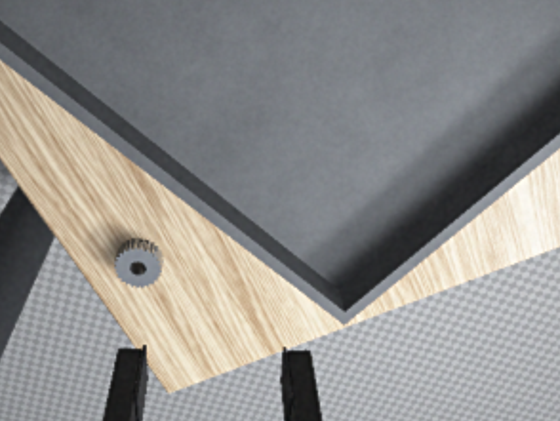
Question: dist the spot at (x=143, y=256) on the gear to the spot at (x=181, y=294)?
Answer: 4.9 centimetres or so.

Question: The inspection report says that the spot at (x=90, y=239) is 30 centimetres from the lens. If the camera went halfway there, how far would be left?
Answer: That comes to 15 centimetres.

